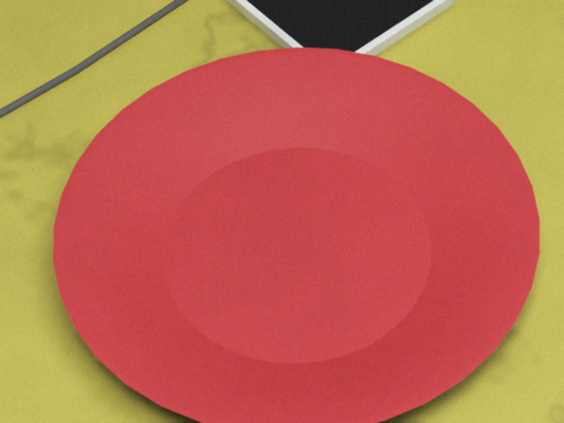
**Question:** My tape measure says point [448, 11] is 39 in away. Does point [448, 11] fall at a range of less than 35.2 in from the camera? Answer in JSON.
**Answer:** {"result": false}

